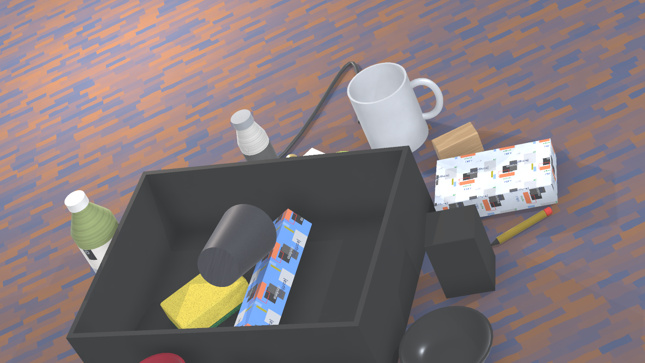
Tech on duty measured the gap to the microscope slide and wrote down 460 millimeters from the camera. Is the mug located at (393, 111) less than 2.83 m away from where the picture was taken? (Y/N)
Y.
